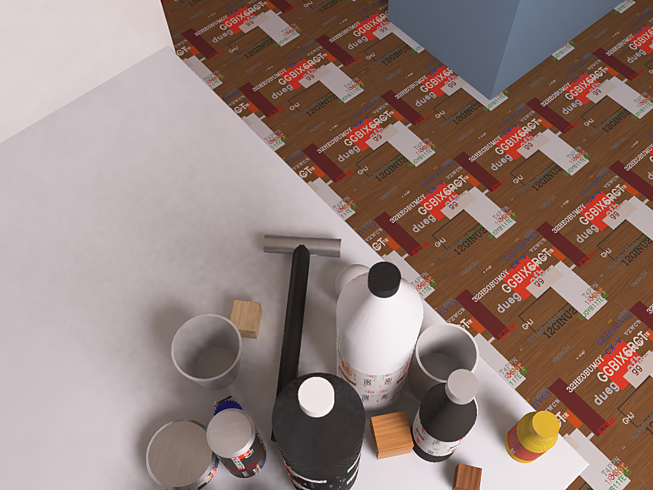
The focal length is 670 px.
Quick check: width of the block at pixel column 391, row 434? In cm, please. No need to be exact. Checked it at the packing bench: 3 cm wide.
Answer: 3 cm
